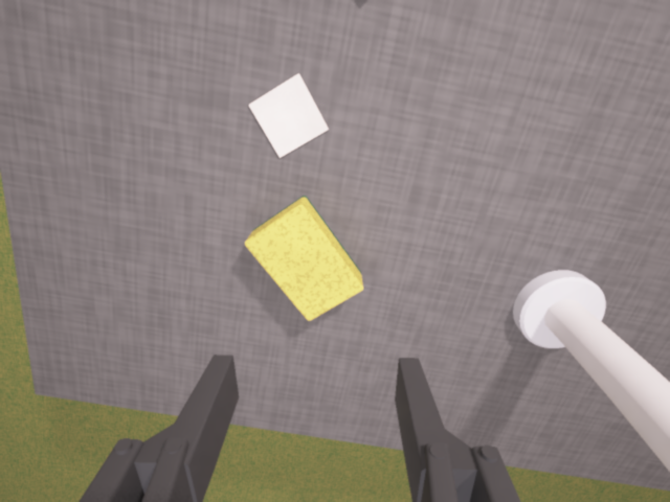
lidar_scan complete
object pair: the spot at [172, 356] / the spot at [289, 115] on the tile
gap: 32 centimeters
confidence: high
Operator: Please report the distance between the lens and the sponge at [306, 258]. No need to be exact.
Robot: 35 centimeters from the camera.
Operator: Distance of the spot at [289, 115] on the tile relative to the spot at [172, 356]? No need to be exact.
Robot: From what you told me, 32 centimeters.
